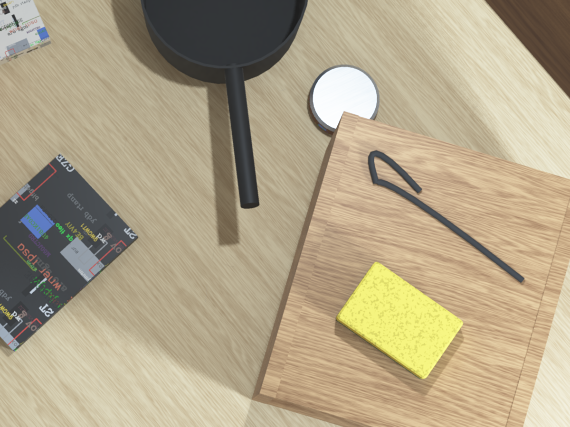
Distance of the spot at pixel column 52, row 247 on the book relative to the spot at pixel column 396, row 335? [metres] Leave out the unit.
0.5
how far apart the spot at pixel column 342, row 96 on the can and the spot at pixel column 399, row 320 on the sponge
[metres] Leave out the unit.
0.41
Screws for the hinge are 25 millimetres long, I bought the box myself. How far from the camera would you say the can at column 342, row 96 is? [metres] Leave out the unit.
2.39
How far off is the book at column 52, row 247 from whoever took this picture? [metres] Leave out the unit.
2.37
